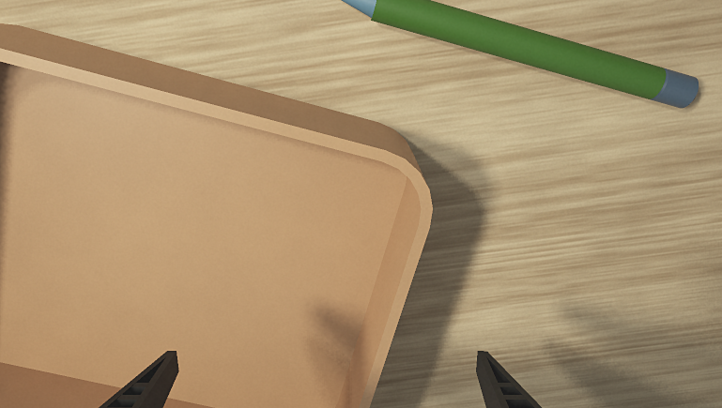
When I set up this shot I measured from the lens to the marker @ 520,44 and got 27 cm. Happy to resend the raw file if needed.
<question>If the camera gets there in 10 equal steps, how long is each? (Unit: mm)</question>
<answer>27 mm.</answer>
